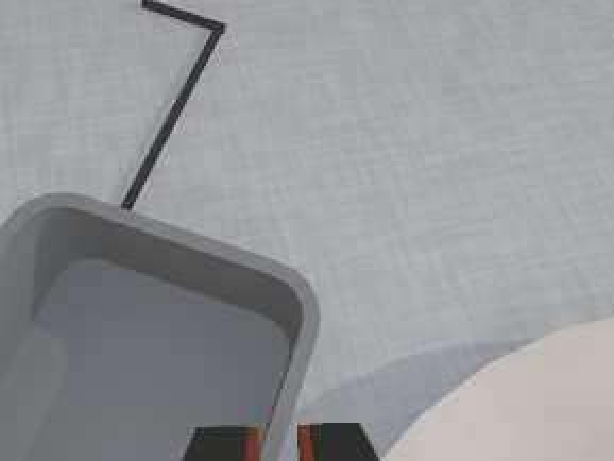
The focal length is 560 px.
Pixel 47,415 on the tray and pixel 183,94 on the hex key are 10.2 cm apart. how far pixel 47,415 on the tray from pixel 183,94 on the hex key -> It's 10.2 cm.
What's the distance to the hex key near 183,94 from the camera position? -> 17.5 cm from the camera.
